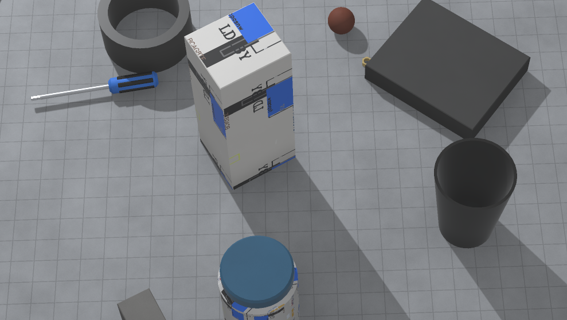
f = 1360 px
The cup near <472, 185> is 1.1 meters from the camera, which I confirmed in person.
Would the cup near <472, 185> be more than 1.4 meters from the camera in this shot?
No
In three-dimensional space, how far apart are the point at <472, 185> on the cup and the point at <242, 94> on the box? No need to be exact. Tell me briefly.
Straight line: 0.2 meters.
